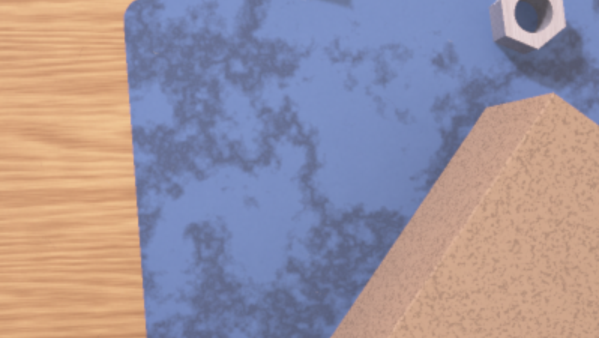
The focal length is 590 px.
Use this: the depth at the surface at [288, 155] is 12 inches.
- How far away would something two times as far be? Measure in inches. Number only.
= 24
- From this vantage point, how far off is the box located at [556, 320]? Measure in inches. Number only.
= 9.4
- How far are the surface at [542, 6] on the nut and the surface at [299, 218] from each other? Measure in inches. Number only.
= 6.4
